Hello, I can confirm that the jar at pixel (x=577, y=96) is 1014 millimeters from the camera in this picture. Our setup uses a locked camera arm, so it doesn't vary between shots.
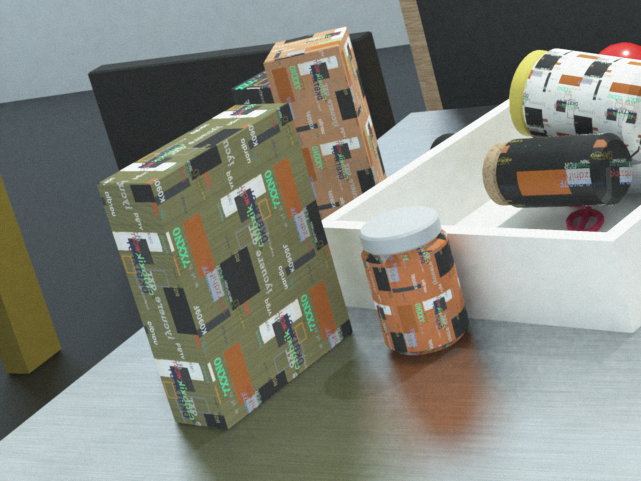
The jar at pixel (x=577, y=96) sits 1014 millimeters from the camera.
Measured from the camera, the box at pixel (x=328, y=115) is 1058 millimeters away.
